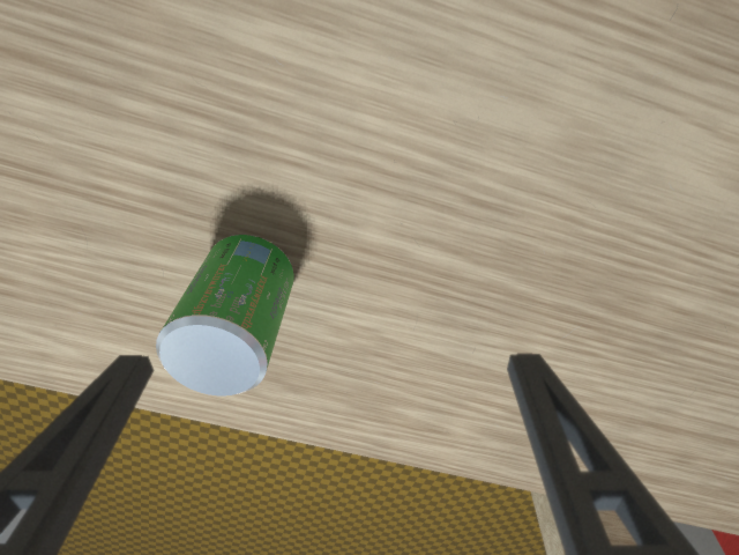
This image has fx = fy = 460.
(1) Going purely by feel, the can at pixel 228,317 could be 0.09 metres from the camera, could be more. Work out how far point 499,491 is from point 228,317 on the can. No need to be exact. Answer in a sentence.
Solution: A straight line from point 228,317 on the can to point 499,491 would be 2.21 metres long.
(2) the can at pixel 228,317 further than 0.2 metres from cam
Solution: yes
